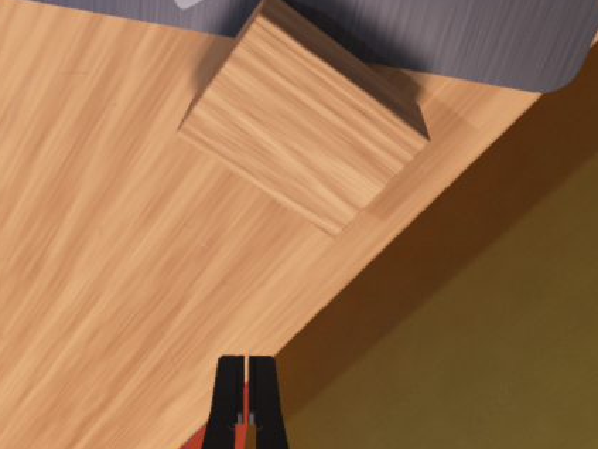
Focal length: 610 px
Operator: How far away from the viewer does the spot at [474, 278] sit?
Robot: 0.733 meters
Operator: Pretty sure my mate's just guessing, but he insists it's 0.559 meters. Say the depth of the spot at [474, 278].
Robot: 0.733 meters
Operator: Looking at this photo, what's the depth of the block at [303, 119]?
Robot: 0.239 meters
